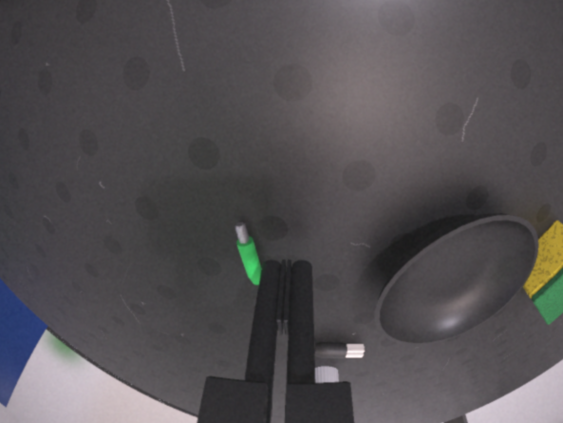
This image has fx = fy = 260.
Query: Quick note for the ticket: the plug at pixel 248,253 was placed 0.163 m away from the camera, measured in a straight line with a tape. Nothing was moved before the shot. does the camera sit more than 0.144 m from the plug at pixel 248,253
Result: yes
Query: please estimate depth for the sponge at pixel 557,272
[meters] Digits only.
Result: 0.124
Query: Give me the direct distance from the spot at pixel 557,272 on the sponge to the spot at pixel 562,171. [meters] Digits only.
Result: 0.082
